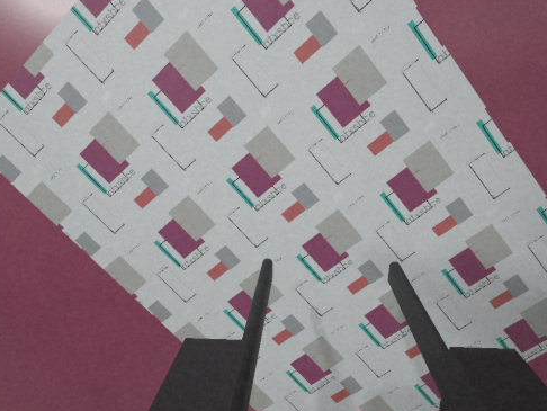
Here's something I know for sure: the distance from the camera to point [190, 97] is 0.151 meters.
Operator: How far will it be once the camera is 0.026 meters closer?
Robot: It works out to 0.125 meters.
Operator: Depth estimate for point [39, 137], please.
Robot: It's 0.167 meters away.
